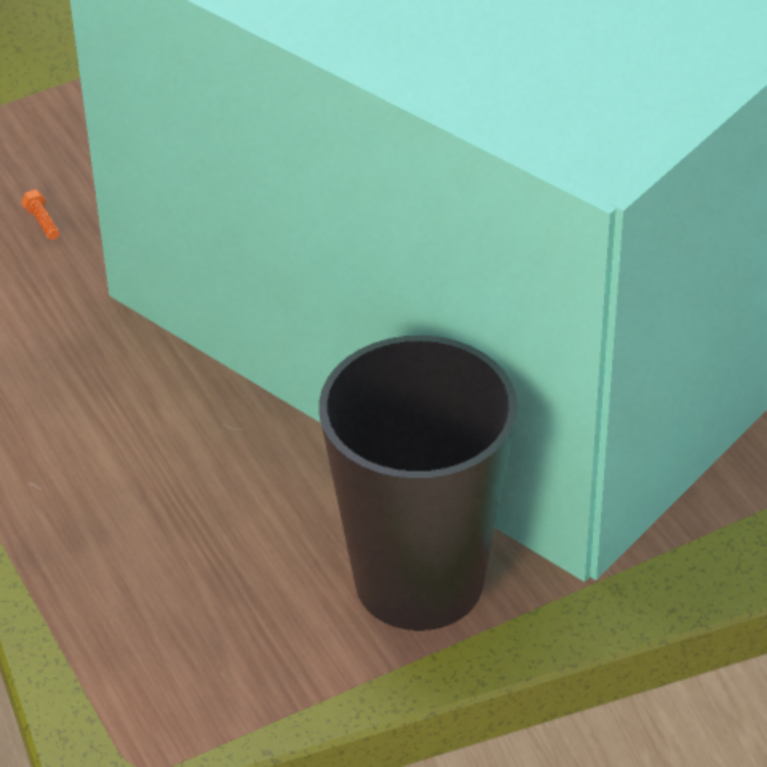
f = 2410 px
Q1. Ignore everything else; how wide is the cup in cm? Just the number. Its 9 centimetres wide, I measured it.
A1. 9

